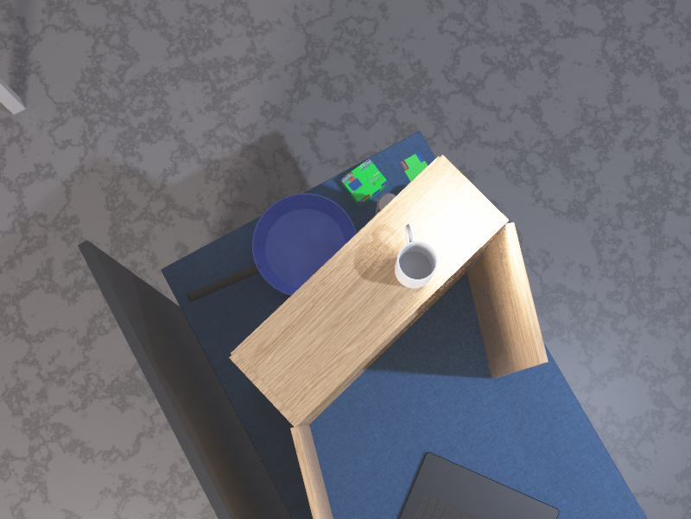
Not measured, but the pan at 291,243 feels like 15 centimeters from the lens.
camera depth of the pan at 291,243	224 centimeters
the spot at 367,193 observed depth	224 centimeters
